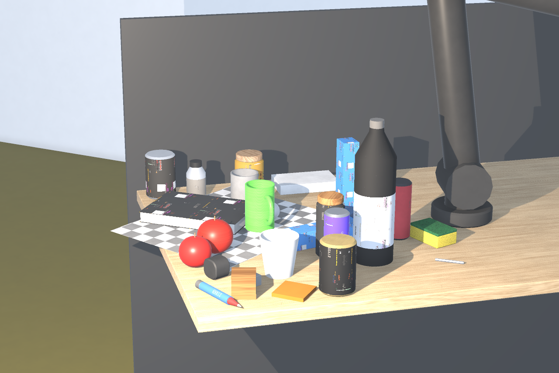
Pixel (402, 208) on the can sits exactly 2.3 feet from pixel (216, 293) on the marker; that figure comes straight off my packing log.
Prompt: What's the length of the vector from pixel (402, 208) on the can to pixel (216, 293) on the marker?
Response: 2.3 feet

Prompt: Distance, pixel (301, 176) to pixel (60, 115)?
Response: 14 feet

